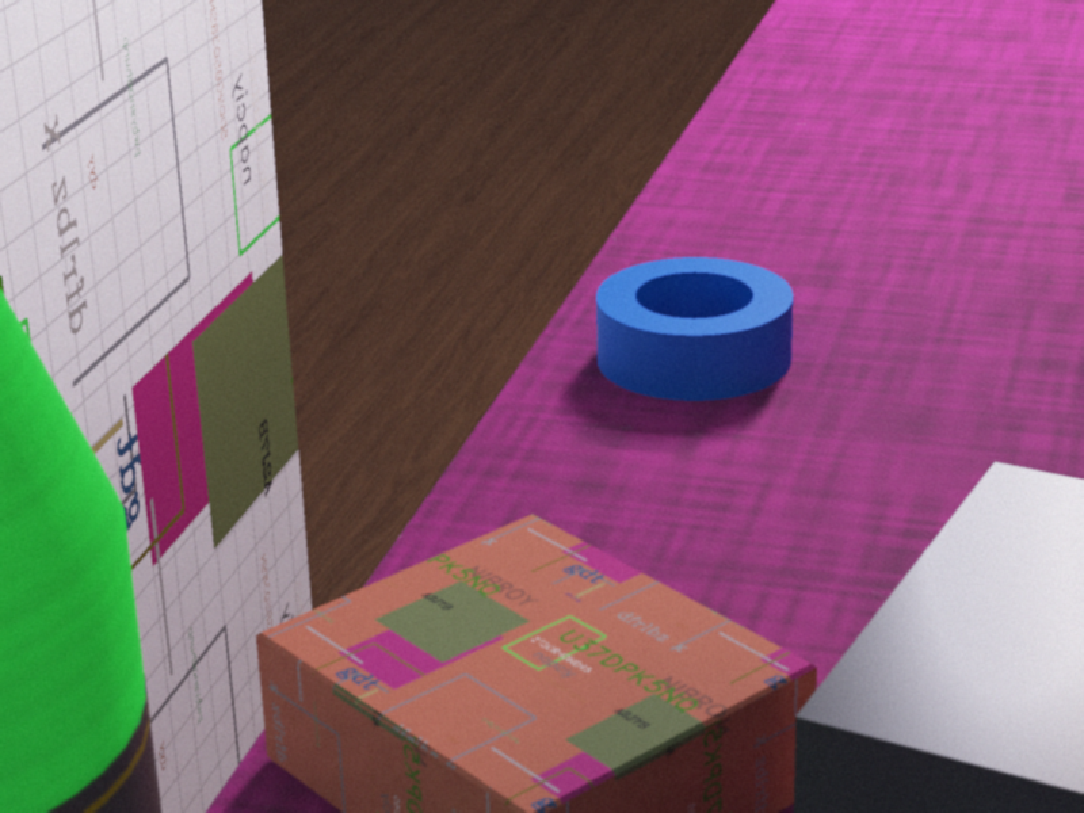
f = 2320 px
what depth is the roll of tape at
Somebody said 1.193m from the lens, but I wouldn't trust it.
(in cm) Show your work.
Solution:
Physical size ≈ 5.2 cm
Edge pixels: (596, 329), (791, 329)
Size in the image = 791 - 596 = 195 px
Distance from the camera = focal length · physical size / size in the image = 2320 · 5.2 / 195 = 61.9 cm
